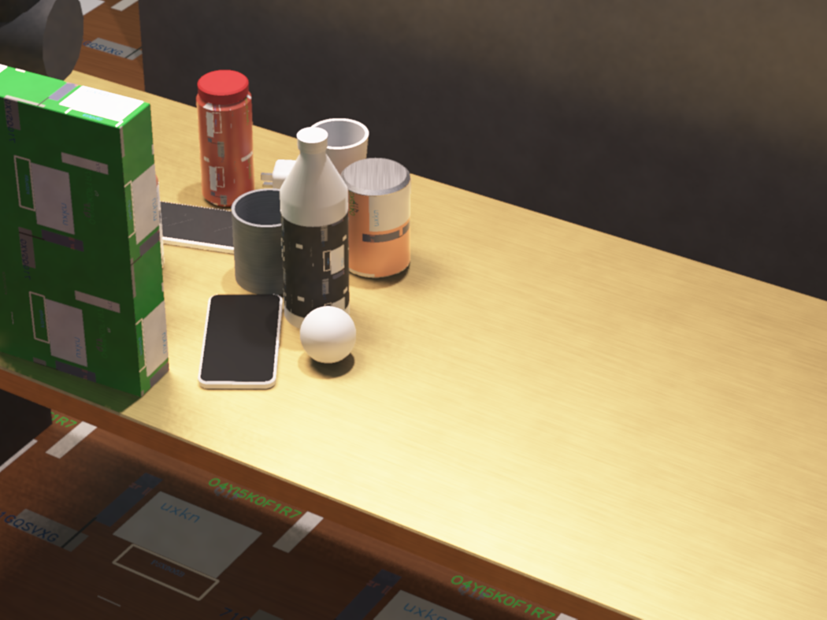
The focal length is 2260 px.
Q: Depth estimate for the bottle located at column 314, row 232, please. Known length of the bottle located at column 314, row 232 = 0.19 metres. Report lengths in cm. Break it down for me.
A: Actual size ≈ 19.0 cm (given)
Opposite edges: (311, 127), (317, 308)
Apparent size = √((317 − 311)² + (308 − 127)²) = 181 px
Distance = focal length × actual size ÷ apparent size = 2260 × 19.0 ÷ 181 = 237.2 cm
